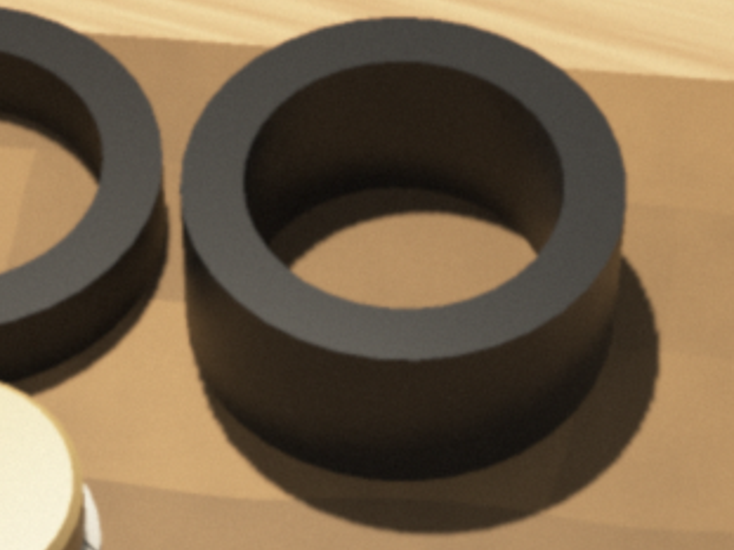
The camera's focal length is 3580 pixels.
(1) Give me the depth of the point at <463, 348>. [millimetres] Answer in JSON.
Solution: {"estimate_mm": 812}
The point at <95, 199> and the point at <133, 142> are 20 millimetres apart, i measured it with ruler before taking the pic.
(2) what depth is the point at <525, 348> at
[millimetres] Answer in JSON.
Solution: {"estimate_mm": 818}
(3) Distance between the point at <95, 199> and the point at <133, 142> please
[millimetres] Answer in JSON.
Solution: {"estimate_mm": 20}
